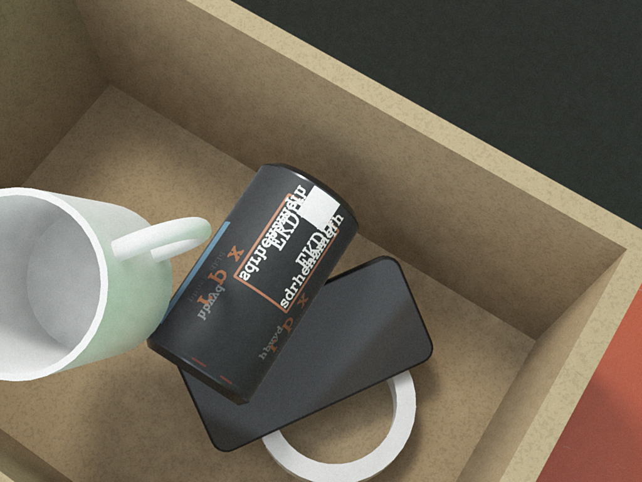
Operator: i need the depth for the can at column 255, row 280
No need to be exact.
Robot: Estimated at 42 cm.
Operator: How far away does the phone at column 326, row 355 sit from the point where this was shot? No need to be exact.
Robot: Close to 48 cm.
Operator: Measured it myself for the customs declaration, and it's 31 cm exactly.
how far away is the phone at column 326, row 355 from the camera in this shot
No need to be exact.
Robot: The depth is 31 cm.
